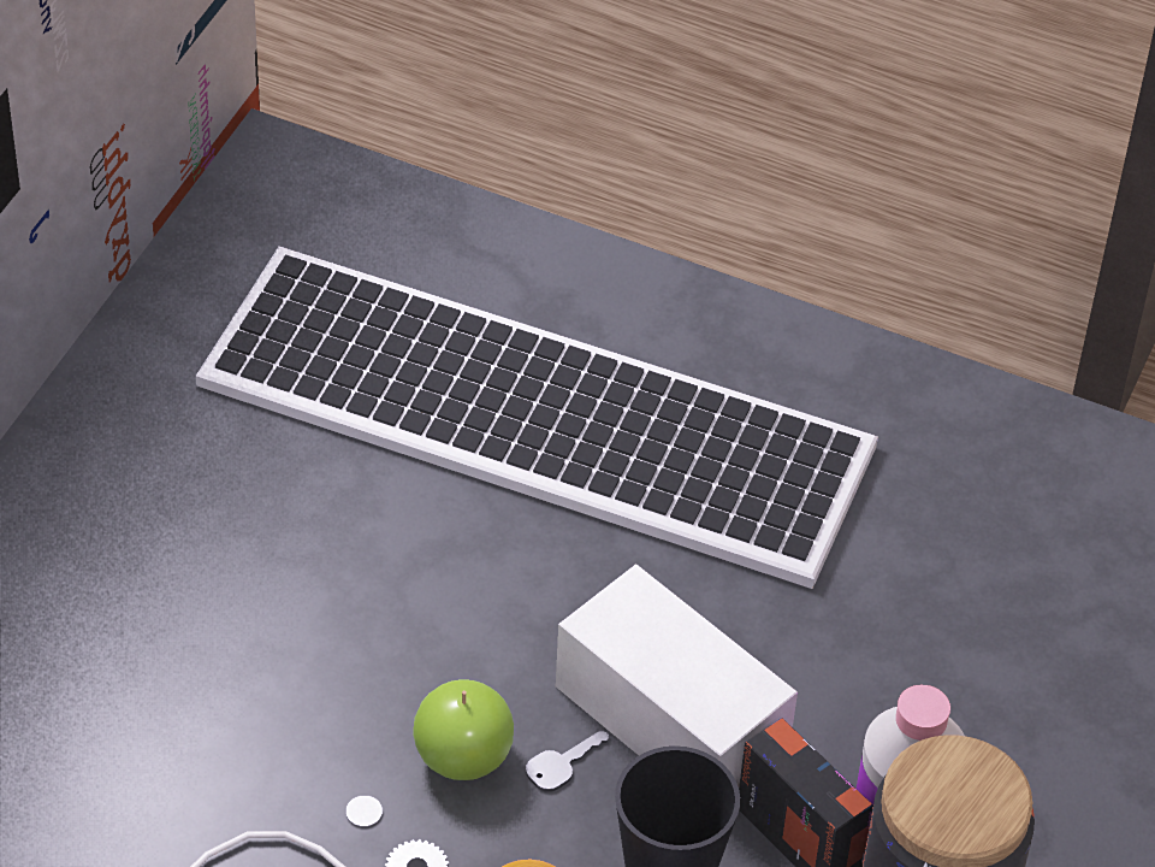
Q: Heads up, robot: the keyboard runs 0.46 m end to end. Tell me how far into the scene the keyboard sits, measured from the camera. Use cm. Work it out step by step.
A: Physical size = 46.0 cm (given)
Edge pixels: (236, 312), (846, 513)
Size in the image = sqrt((846 - 236)^2 + (513 - 312)^2) = 642 px
Focal length ≈ 3330 px
Depth = focal length * physical size / size in the image = 3330 * 46.0 / 642 = 238.6 cm
